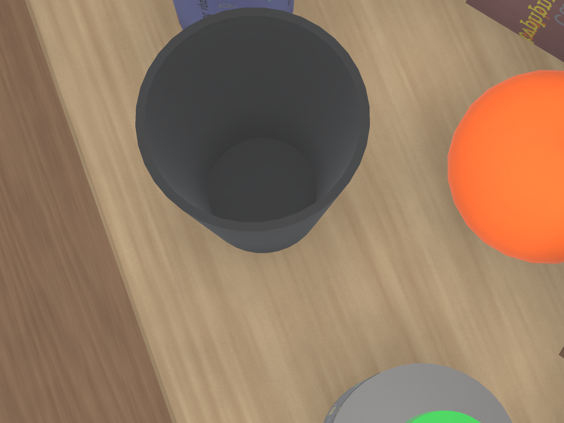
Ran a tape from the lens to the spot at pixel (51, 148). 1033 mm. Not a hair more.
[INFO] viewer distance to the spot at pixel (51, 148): 1033 mm
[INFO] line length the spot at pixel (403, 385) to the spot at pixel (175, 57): 104 mm
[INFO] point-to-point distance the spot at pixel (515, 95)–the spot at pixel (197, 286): 122 mm
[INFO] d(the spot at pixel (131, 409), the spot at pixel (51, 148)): 299 mm
